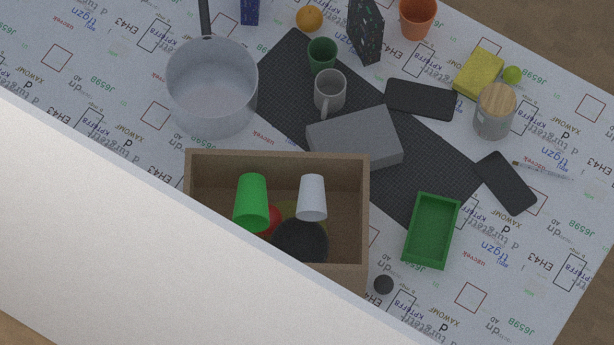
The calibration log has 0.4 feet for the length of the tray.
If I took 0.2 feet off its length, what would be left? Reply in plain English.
That would be 0.2 feet.

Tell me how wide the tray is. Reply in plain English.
0.2 feet

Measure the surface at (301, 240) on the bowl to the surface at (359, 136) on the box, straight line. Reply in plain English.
0.7 feet

